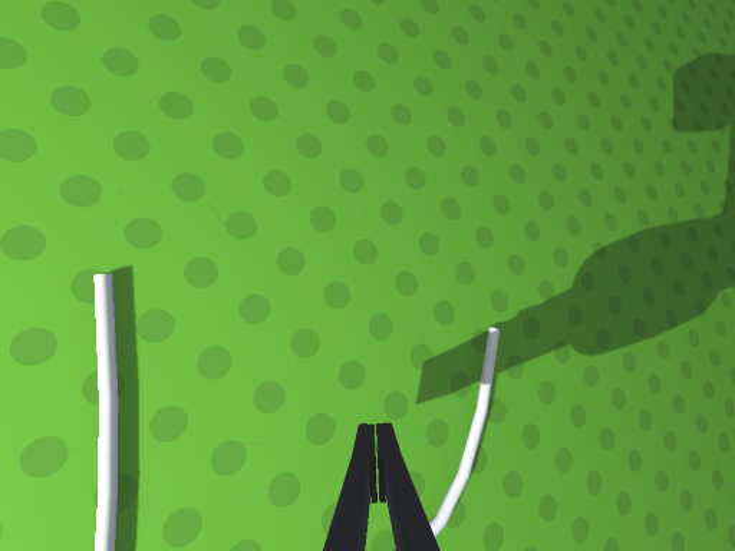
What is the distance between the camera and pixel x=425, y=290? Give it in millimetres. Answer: Pixel x=425, y=290 sits about 218 millimeters away.
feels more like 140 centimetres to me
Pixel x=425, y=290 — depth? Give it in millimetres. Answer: Its depth is about 218 millimeters.
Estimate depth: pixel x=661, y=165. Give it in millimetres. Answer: That's 333 millimeters.
